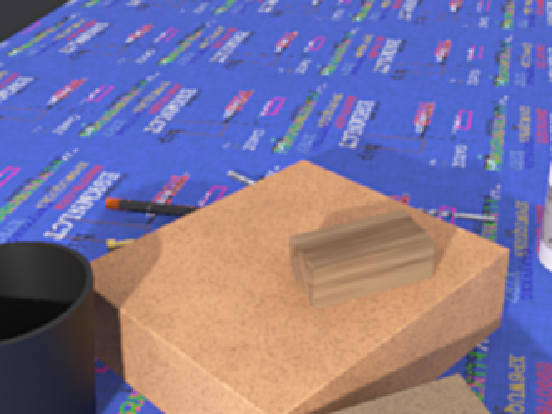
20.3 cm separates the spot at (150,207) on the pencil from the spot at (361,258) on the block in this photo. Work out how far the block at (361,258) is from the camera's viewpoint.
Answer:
33.8 cm
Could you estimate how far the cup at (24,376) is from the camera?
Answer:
30.9 cm
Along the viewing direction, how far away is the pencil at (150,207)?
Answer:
50.6 cm
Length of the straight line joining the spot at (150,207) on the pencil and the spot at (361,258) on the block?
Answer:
20.3 cm
